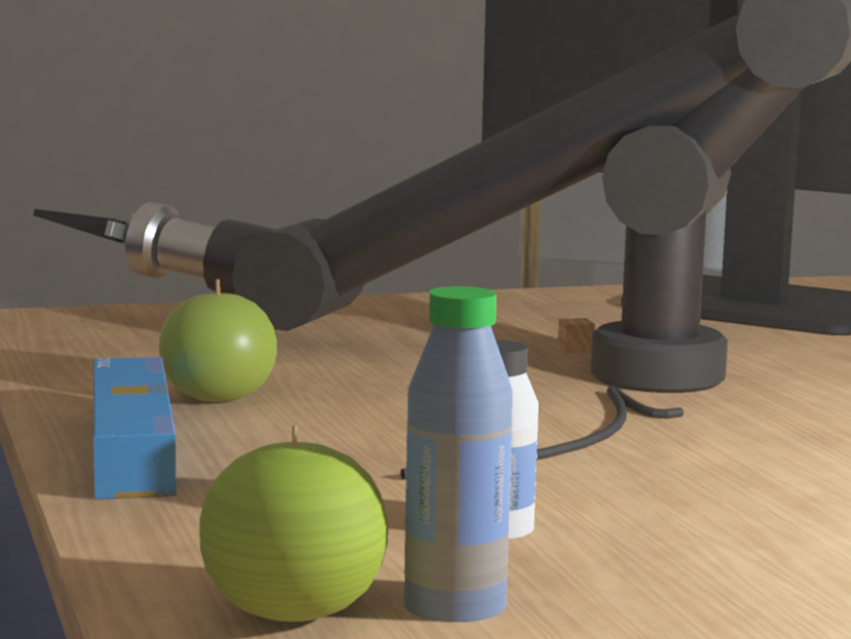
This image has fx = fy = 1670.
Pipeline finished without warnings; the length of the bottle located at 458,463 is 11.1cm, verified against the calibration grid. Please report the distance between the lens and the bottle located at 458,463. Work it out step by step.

Physical span ≈ 11.1 cm, as given
Endpoints: (454, 622), (463, 287)
Span in the image = √((463 − 454)² + (622 − 287)²) = 335 px
Depth = focal length × physical span / span in the image = 1670 × 11.1 / 335 = 55.3 cm
